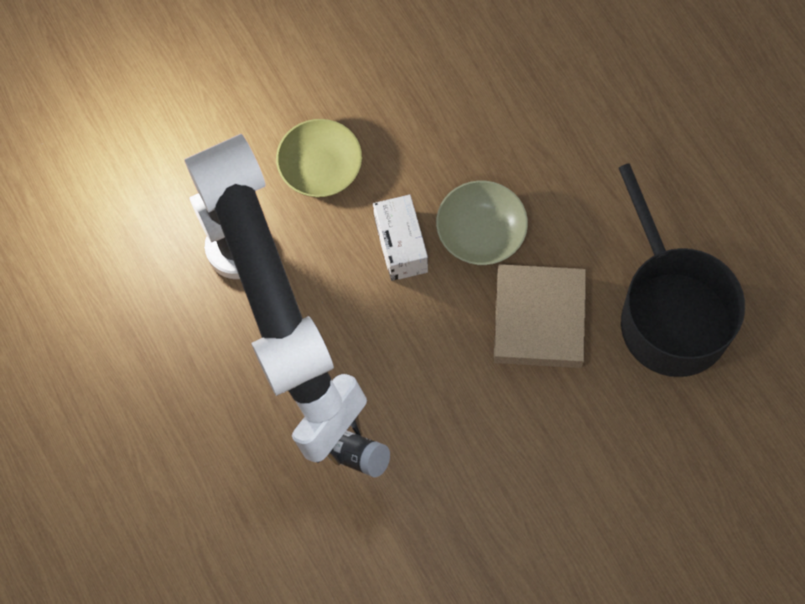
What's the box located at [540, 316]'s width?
0.5 feet

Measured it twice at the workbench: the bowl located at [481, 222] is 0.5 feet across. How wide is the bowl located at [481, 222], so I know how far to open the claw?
0.5 feet

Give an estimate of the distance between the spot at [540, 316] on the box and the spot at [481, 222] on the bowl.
0.7 feet

